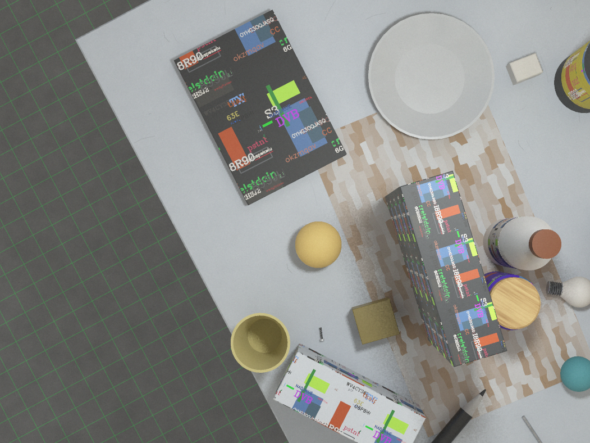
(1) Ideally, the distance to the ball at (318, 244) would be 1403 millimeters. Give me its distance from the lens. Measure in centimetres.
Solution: Looks like 122.3 cm.
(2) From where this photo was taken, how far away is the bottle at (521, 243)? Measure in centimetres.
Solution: Roughly 109.5 cm from the viewpoint.
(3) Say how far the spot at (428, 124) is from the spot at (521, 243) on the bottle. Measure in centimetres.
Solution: About 23.5 cm.
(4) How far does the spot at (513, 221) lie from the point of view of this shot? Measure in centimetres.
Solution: That's 113.4 cm.
